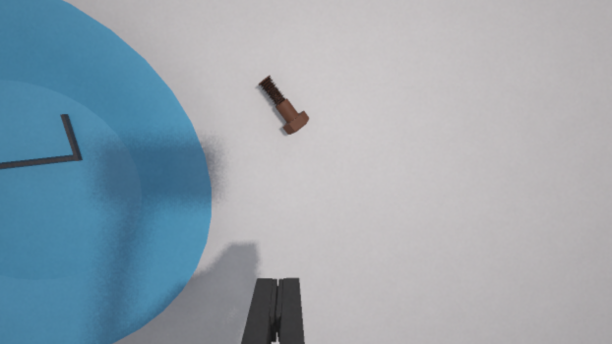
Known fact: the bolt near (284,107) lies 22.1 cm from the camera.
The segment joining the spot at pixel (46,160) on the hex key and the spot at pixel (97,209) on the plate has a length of 5.3 cm.
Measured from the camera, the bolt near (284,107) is 22.1 cm away.
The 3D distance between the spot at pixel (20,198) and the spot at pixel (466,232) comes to 44.9 cm.
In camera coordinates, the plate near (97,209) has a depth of 22.4 cm.
